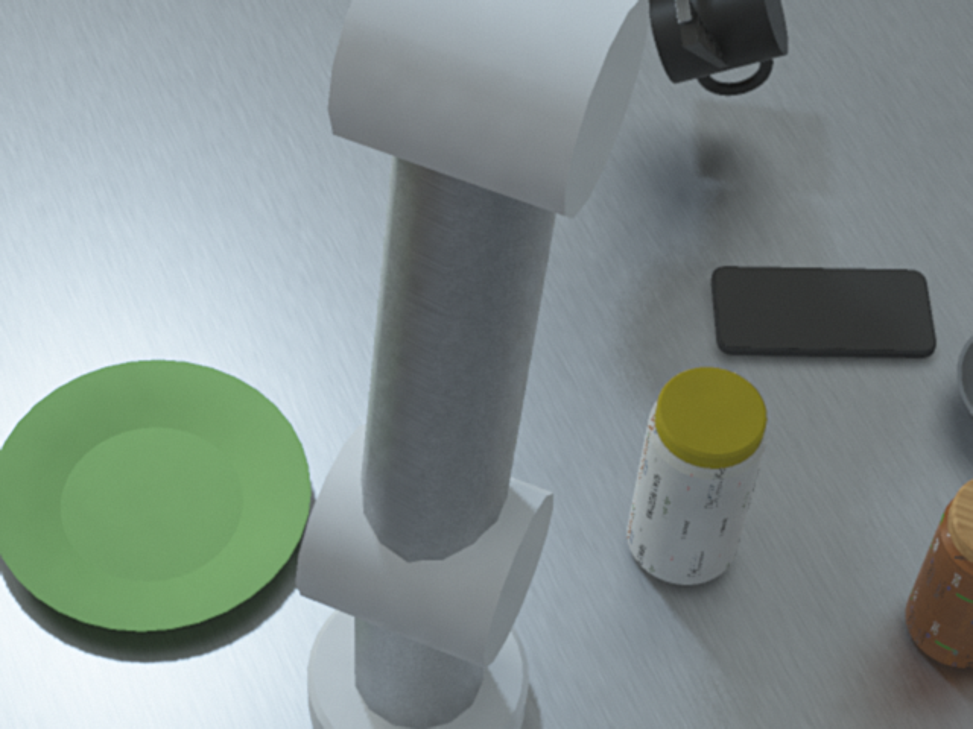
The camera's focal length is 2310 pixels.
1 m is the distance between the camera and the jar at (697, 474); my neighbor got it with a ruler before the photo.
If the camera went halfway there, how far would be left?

0.5 m

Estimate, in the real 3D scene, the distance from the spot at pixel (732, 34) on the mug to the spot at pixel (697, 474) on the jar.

0.28 m

